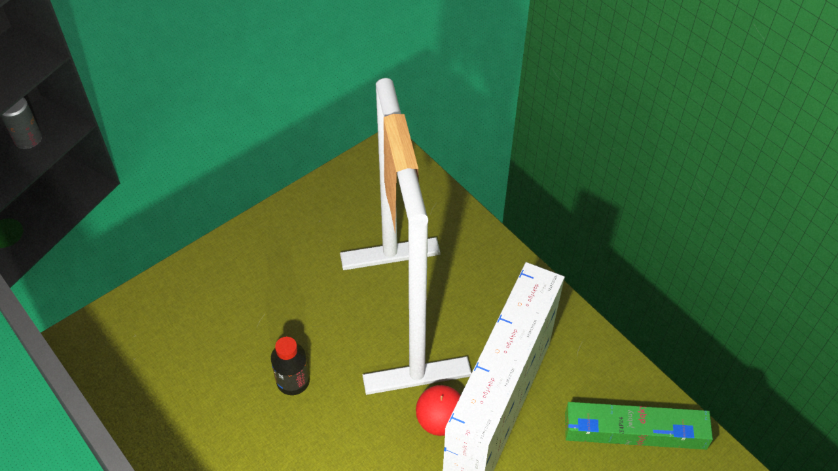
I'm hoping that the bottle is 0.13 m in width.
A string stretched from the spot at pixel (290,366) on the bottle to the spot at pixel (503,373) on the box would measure 0.32 m.
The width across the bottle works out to 0.05 m.
